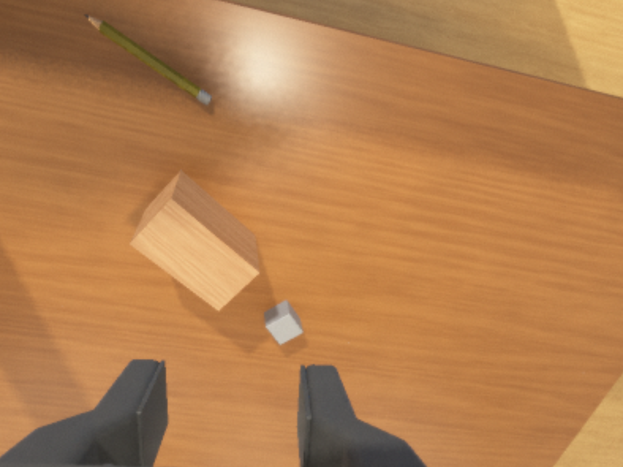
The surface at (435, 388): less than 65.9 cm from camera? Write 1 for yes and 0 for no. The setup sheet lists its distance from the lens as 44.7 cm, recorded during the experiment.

1

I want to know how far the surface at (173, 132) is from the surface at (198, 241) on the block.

approximately 8.5 cm

